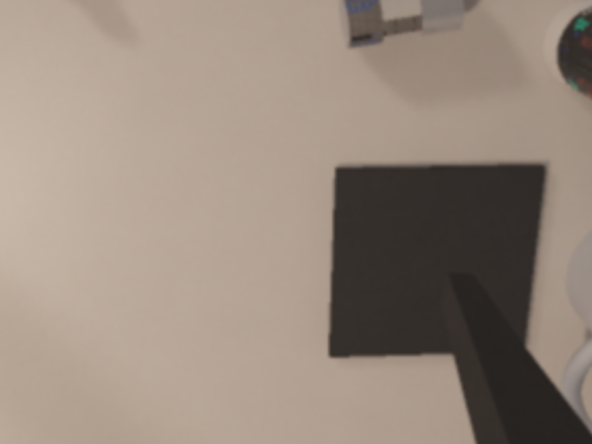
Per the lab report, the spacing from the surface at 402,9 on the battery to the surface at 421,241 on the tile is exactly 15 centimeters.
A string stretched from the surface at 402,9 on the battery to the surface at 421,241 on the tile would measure 15 centimeters.
